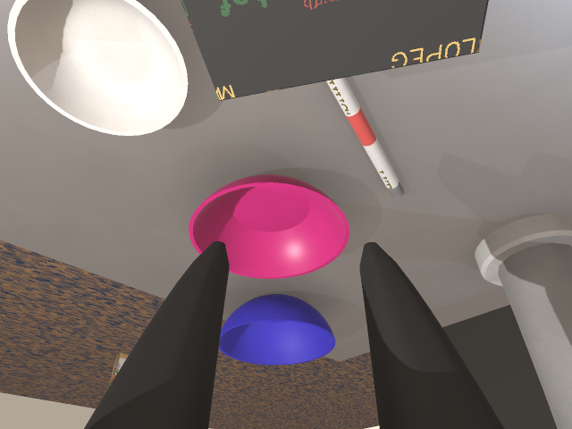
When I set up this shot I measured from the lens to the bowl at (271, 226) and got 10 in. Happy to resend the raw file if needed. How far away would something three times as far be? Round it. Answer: 30 in
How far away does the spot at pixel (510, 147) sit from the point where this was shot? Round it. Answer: 8 in
